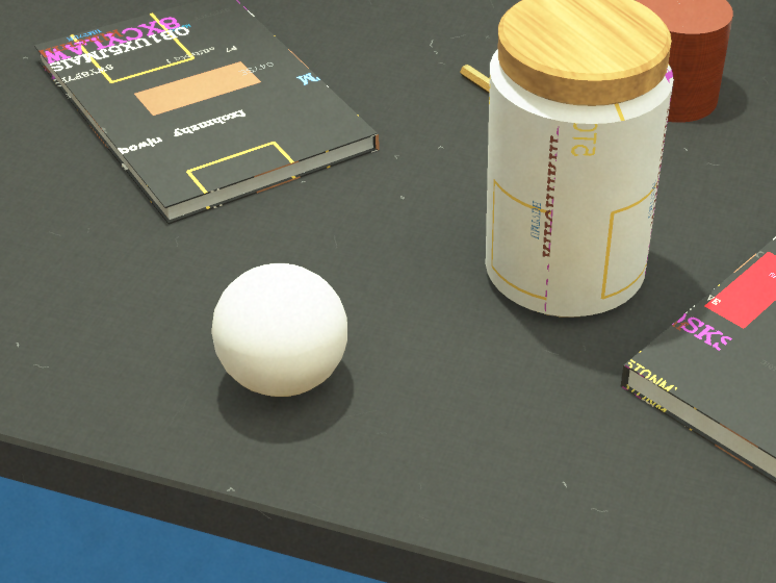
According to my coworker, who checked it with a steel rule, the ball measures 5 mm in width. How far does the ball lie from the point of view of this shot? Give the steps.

5 mm can't be right, so I'll go by the picture.
Real size ≈ 5.4 cm
Opposite edges: (212, 330), (346, 330)
Size in the image = 346 − 212 = 134 px
Focal length ≈ 1230 px
Depth = focal length × real size / size in the image = 1230 × 5.4 / 134 = 49.6 cm
